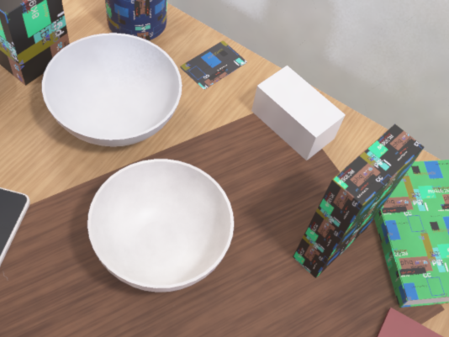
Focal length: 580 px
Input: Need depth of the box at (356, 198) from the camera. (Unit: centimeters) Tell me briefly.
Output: The box at (356, 198) sits about 53.6 cm away.
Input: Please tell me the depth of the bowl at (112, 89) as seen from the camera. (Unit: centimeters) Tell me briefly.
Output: Estimated at 79.3 cm.
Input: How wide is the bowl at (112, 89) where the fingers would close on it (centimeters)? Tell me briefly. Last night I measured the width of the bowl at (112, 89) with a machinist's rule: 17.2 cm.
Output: 17.2 cm
